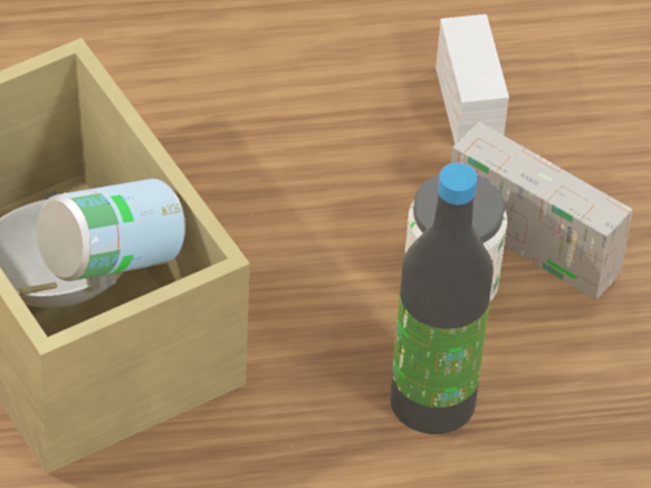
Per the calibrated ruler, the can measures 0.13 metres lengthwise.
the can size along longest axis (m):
0.13
